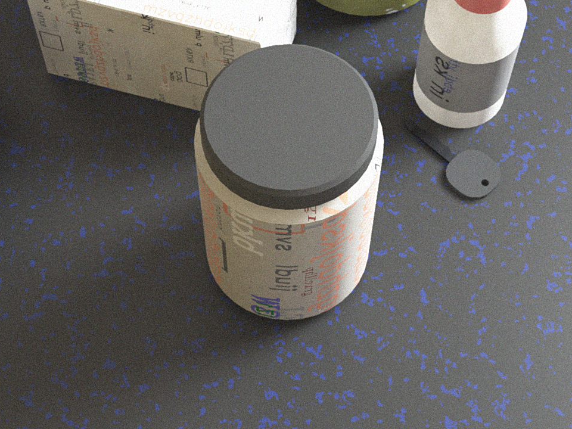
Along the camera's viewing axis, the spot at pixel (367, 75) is 676mm out.
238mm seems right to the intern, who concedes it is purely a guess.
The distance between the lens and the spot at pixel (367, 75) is 676mm.
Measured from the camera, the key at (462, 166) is 647mm away.
